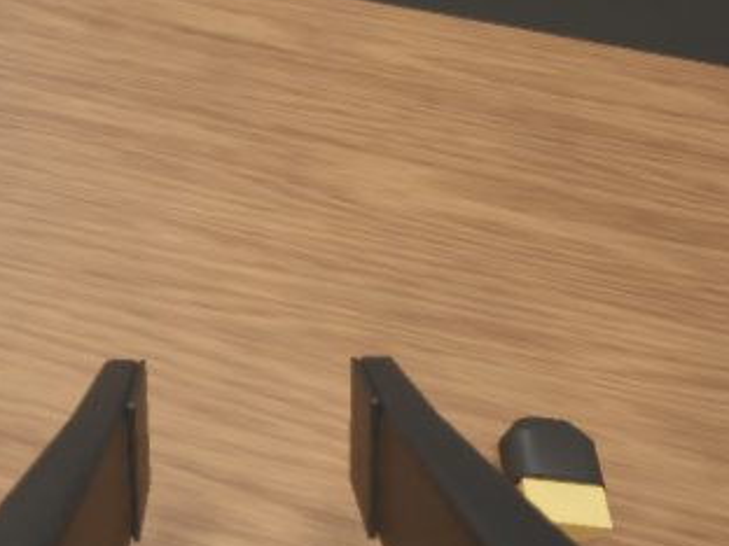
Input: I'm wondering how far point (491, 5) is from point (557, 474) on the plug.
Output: 72.9 inches
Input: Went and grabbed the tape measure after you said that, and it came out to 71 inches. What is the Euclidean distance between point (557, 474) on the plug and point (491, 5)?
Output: 71 inches
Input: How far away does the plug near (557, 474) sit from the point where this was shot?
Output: 9 inches
